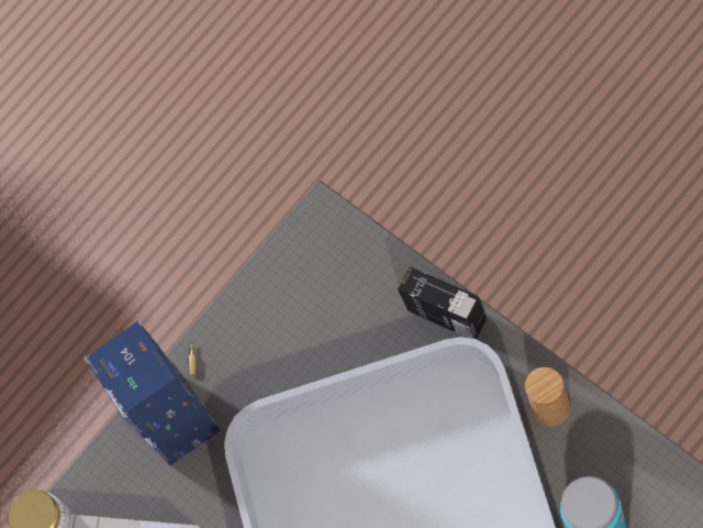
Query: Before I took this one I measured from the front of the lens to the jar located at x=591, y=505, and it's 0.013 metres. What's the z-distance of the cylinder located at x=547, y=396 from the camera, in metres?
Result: approximately 2.28 metres
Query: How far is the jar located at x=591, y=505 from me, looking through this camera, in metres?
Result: About 2.18 metres, going by the photo. Is 0.013 metres a typo?
